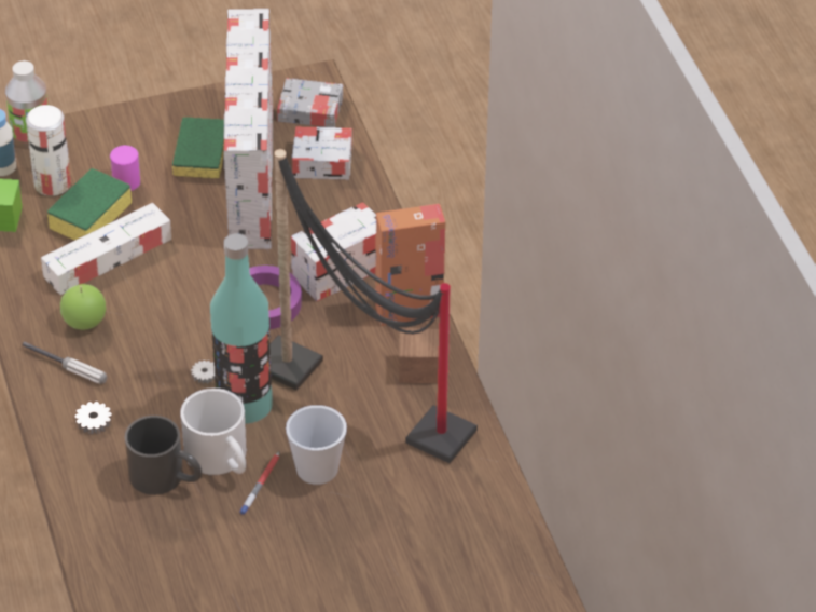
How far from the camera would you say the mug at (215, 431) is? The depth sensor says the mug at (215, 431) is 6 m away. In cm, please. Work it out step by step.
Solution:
Depth ~ 600.0 cm (as stated)
No estimate is needed, so the answer is 600.0 cm.
